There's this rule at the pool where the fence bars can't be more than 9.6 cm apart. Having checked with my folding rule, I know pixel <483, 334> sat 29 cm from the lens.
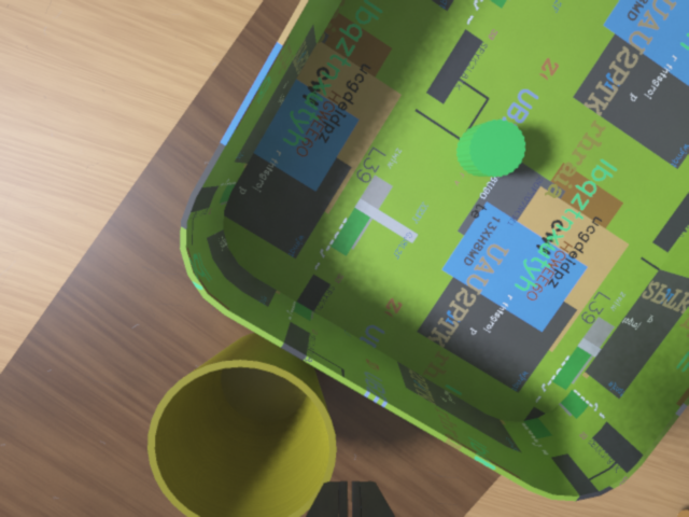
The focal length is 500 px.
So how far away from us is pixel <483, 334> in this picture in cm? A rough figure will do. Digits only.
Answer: 29
